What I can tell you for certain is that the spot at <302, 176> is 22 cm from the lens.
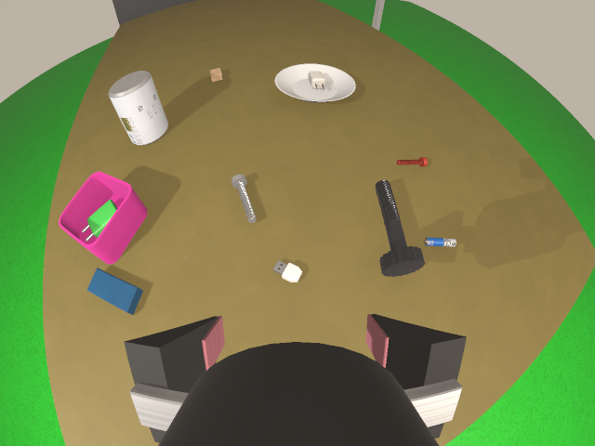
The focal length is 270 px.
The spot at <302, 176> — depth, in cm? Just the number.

22

